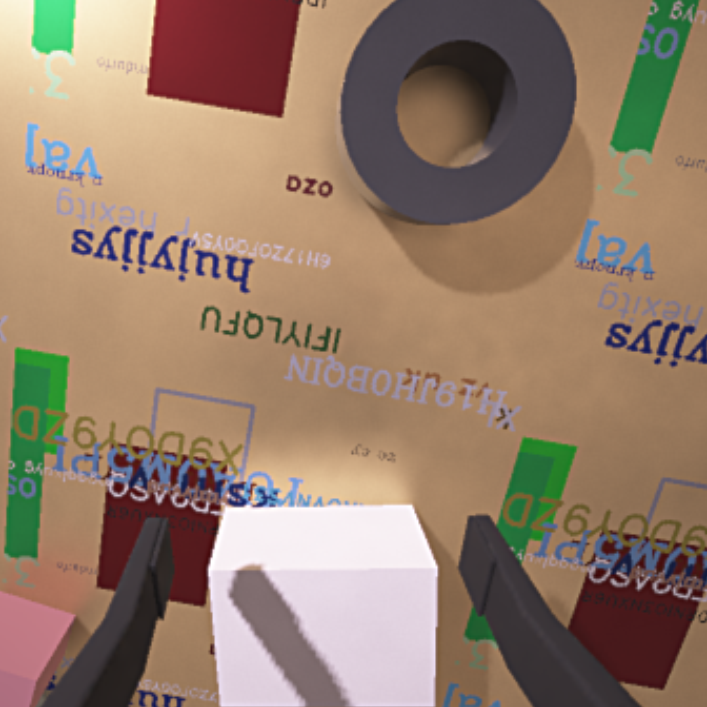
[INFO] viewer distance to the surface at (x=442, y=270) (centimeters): 16.2
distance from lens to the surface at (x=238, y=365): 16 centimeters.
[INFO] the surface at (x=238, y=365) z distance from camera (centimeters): 16
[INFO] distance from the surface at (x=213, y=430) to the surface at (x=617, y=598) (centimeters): 16.2
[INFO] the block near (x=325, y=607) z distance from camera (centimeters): 14.8
